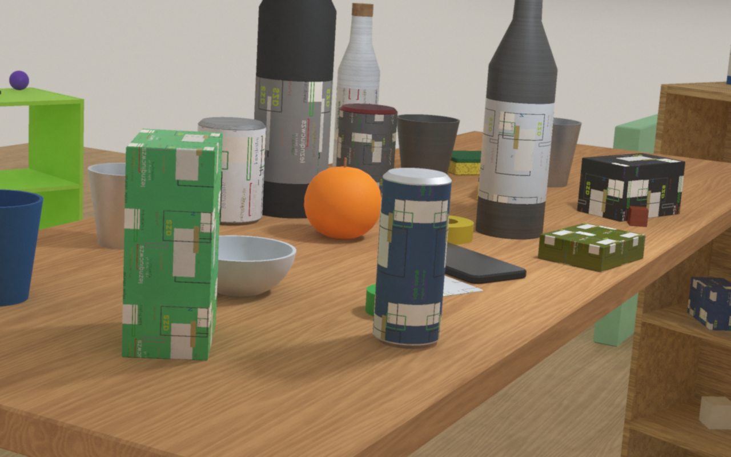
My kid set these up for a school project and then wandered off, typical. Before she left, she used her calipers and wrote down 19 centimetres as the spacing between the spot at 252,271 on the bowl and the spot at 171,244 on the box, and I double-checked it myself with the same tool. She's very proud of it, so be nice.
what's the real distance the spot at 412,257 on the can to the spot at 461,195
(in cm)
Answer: It comes to 75.8 centimetres.
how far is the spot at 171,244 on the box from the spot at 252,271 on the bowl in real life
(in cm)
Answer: Straight line: 19 centimetres.
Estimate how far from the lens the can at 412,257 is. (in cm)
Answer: Depth: 104.4 centimetres.
